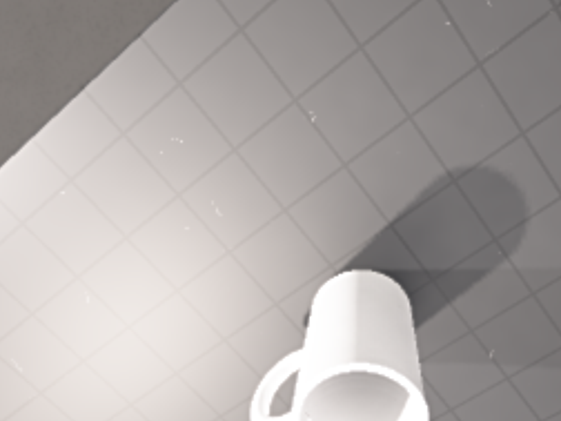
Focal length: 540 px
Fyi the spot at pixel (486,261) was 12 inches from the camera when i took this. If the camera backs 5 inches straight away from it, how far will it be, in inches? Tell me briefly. That would be 17 inches.
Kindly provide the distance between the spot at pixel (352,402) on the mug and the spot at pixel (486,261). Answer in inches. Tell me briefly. Straight line: 4.4 inches.
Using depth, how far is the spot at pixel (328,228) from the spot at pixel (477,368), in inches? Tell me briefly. It comes to 5.3 inches.
